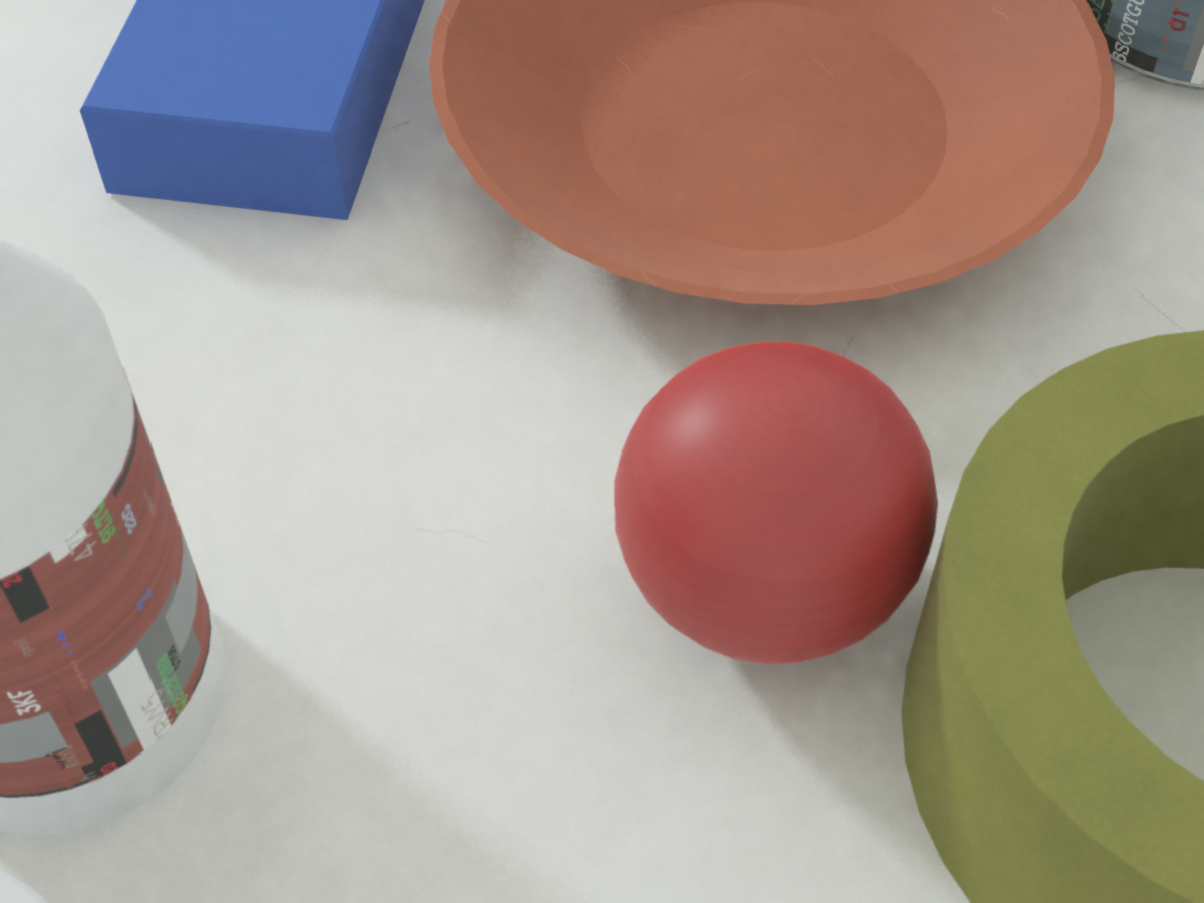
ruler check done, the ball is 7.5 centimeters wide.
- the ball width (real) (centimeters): 7.5
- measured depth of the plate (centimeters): 53.5
